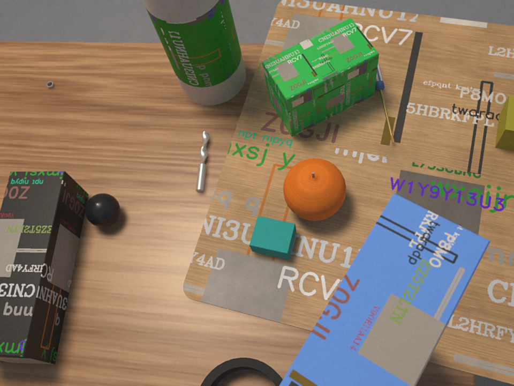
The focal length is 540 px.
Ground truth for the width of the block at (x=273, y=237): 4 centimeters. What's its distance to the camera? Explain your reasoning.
Real span ~ 4.0 cm (given)
Edges: (252, 232), (293, 242)
Apparent span = sqrt((293 - 252)**2 + (242 - 232)**2) = 42 px
Distance from the camera = focal length * real span / apparent span = 540 * 4.0 / 42 = 51.4 cm
